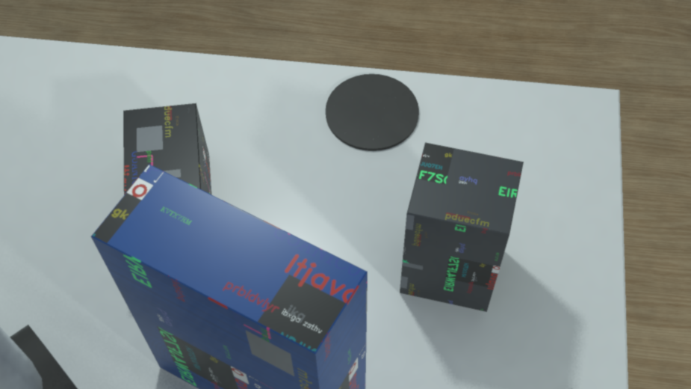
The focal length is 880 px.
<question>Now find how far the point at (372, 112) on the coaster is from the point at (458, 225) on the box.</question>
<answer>0.246 m</answer>
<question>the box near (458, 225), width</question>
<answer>0.077 m</answer>
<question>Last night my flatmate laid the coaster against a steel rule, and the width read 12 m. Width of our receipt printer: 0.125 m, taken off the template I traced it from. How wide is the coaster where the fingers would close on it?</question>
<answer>Roughly 0.09 m. The 12 m figure must have the wrong number or unit.</answer>
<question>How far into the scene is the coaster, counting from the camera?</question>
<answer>0.856 m</answer>
